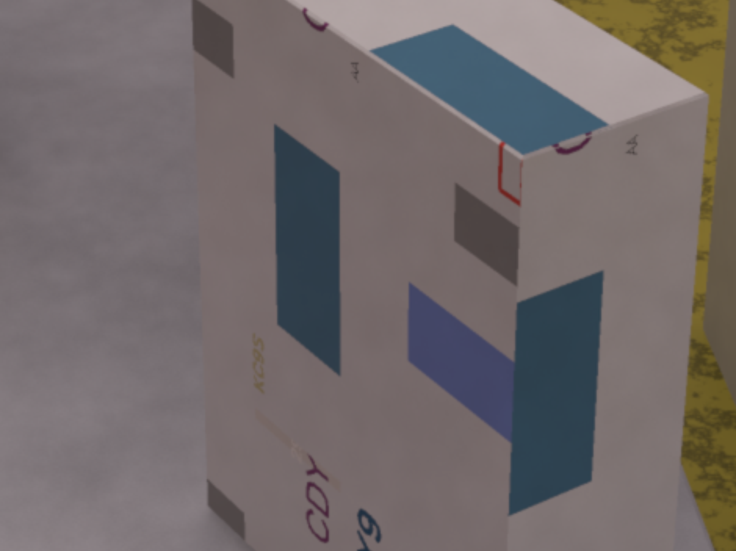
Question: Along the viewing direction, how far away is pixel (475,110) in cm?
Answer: 70.7

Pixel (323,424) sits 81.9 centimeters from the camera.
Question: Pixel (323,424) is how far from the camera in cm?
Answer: 81.9

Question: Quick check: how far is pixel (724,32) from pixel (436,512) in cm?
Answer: 187.1

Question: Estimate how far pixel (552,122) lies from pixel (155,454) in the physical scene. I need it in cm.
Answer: 27.3

